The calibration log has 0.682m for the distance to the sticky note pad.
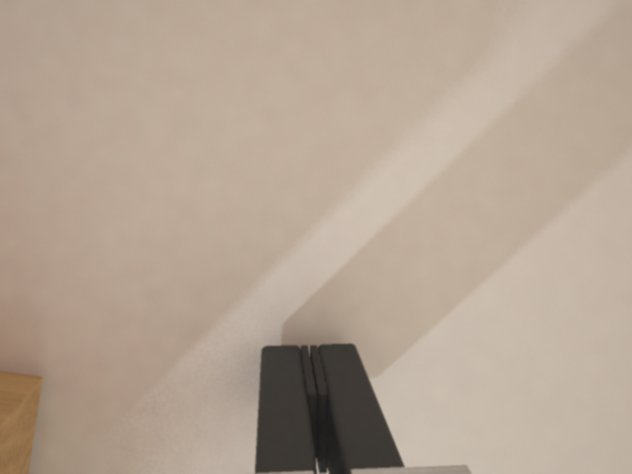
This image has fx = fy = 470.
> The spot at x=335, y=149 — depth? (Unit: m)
The spot at x=335, y=149 has a depth from the camera of 0.14m.
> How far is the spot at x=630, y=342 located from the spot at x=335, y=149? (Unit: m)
Between the spot at x=630, y=342 and the spot at x=335, y=149, the distance is 0.125m.
